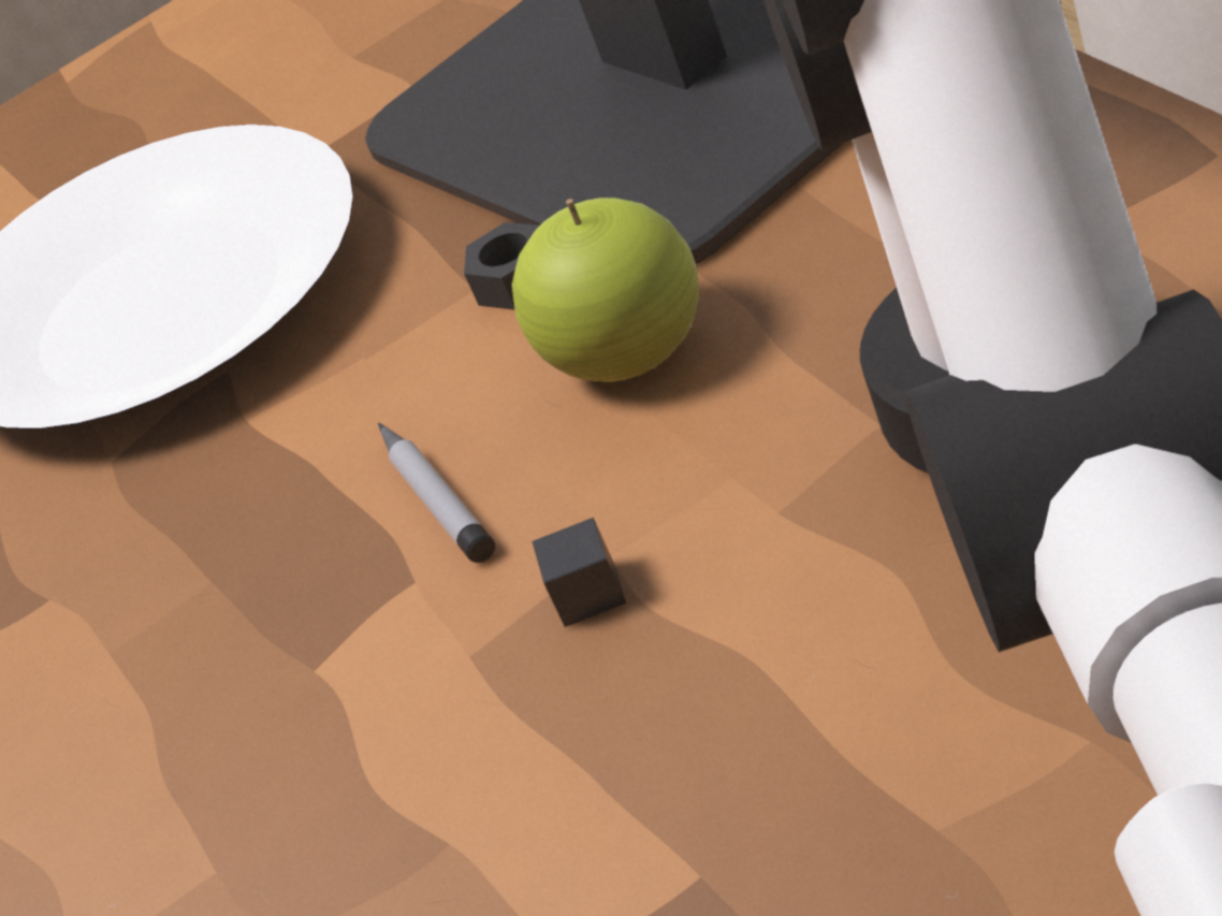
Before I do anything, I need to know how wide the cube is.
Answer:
2.4 centimeters.
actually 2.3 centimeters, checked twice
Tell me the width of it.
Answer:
2.3 centimeters.
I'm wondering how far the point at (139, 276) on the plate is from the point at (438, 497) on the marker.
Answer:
25.1 centimeters.
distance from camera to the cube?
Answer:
74.1 centimeters.
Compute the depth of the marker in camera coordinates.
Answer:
80.8 centimeters.
